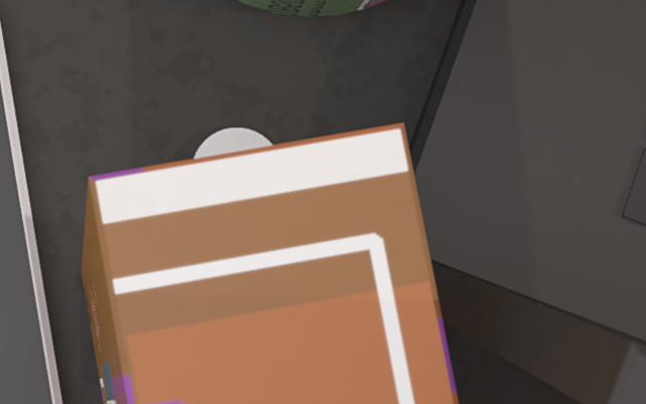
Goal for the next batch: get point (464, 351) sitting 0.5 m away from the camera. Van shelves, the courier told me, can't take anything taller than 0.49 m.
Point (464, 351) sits 0.418 m from the camera.
